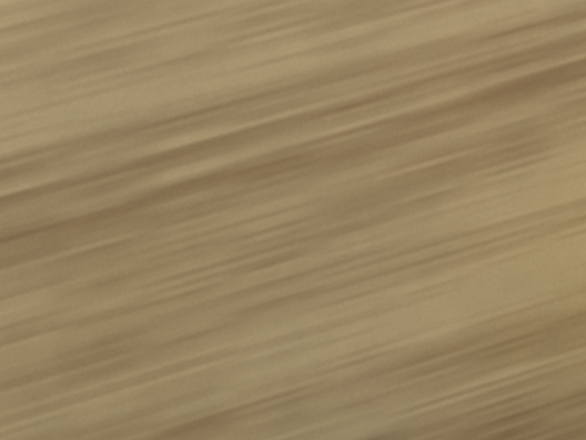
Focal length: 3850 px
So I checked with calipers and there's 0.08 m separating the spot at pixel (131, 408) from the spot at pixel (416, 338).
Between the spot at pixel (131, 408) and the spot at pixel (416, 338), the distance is 0.08 m.
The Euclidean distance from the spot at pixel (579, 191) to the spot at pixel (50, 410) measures 0.15 m.
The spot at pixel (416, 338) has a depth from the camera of 0.96 m.
